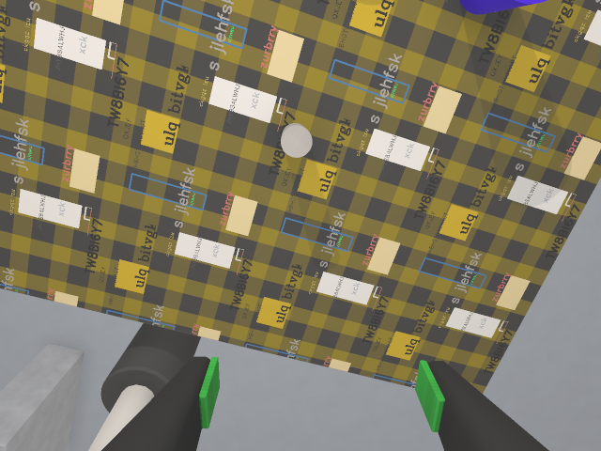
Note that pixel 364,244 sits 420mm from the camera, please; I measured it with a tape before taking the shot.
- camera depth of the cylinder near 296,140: 326mm.
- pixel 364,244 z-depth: 420mm.
